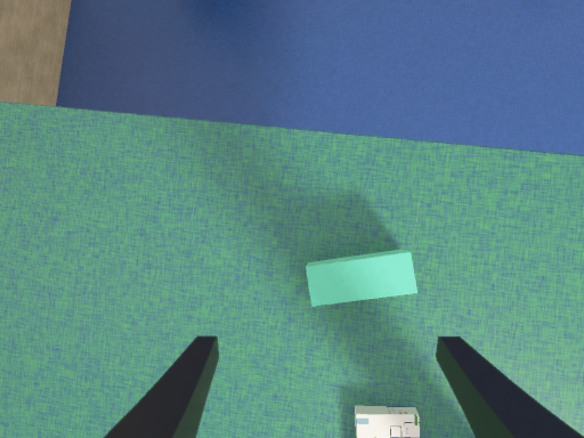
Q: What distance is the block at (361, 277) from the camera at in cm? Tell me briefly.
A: Its depth is about 39.8 centimeters.
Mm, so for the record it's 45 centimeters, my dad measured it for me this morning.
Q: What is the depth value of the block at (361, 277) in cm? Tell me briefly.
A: The camera is 45 centimeters from the block at (361, 277).
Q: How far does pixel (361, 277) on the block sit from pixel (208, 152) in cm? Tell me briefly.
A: It comes to 30 centimeters.
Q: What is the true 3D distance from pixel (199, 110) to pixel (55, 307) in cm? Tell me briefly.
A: 115.4 centimeters
